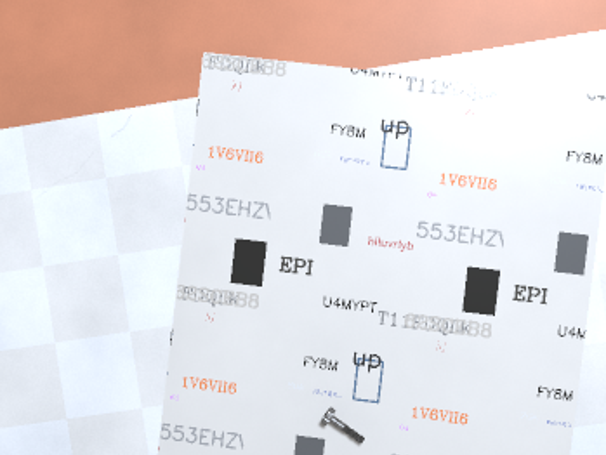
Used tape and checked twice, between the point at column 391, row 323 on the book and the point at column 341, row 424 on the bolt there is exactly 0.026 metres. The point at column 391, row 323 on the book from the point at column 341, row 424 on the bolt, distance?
0.026 metres.

